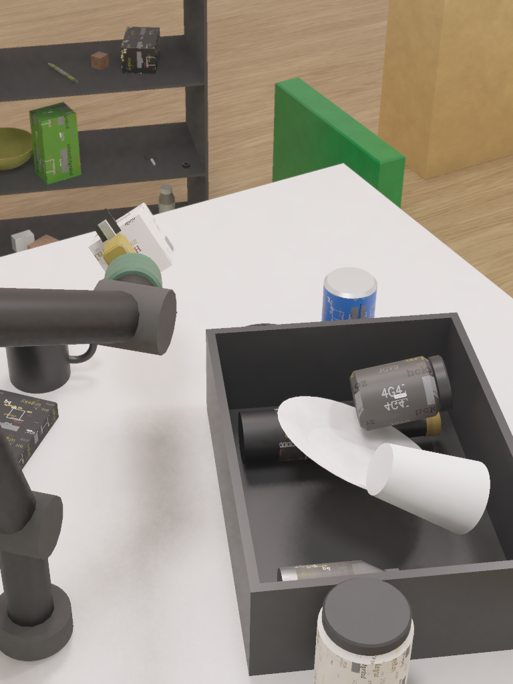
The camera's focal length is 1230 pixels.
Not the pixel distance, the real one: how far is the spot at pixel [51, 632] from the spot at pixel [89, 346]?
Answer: Roughly 43.7 centimetres
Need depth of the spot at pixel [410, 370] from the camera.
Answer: Roughly 133.6 centimetres
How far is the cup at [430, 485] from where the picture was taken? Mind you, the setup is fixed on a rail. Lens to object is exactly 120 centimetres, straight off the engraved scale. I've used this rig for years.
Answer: 120 centimetres
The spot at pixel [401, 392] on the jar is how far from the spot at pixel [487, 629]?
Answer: Roughly 27.6 centimetres
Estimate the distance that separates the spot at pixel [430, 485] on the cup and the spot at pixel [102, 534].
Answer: Roughly 37.4 centimetres
